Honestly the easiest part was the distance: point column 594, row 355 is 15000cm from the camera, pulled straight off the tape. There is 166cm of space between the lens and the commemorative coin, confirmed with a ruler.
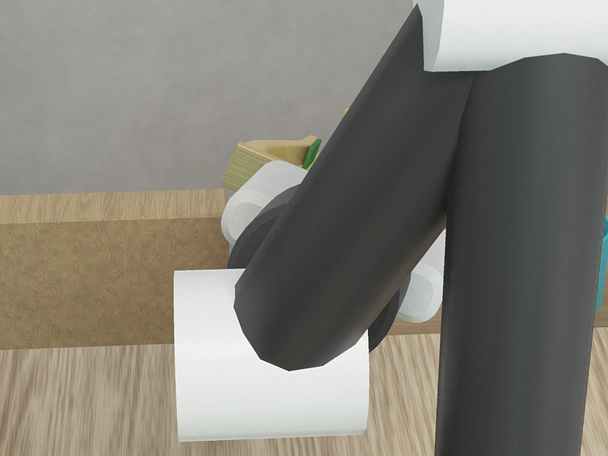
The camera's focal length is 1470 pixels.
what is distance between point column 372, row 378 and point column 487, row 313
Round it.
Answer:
~75cm.
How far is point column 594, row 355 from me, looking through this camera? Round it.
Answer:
That 15000cm doesn't fit this picture. I'd estimate 117cm.
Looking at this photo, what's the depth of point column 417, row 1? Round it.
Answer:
~39cm.
